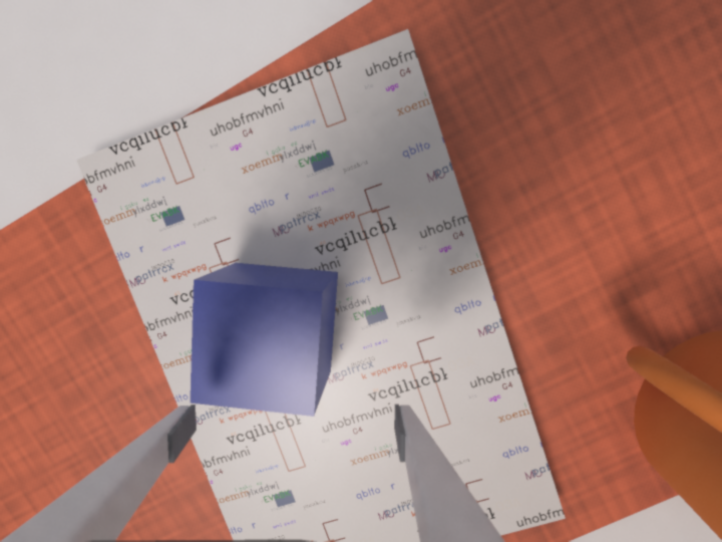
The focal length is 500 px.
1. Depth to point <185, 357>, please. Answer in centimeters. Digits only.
23
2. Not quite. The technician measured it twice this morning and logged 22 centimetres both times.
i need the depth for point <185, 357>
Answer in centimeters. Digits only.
22
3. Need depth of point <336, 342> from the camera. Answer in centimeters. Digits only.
21
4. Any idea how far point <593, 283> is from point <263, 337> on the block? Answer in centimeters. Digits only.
14
